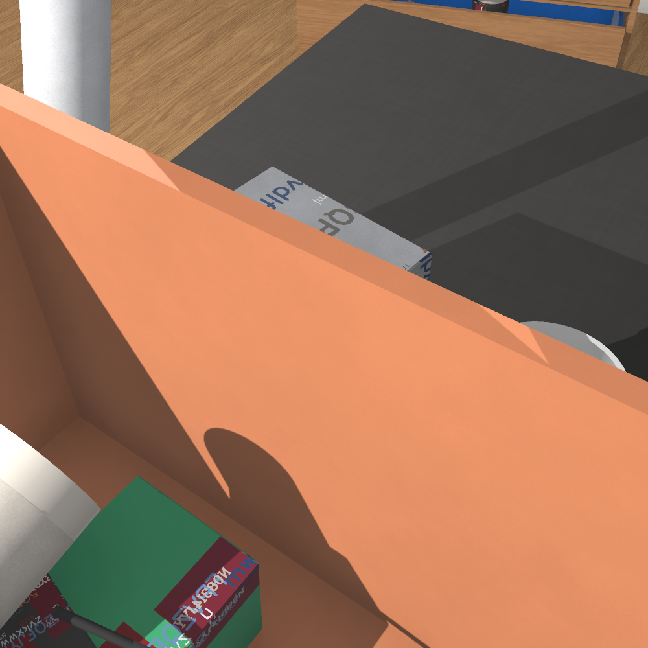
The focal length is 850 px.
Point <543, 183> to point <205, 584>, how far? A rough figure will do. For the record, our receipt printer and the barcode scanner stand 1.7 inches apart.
About 17 inches
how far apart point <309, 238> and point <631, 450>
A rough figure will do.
About 5 inches
